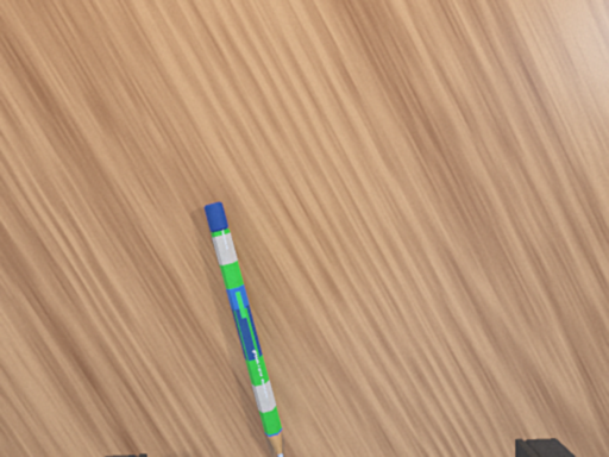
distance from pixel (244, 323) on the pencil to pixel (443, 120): 0.146 m
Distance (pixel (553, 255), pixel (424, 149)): 0.092 m
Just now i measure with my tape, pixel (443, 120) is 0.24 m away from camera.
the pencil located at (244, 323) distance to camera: 0.237 m
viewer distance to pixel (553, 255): 0.25 m
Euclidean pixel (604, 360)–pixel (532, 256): 0.075 m
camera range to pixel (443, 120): 0.24 m
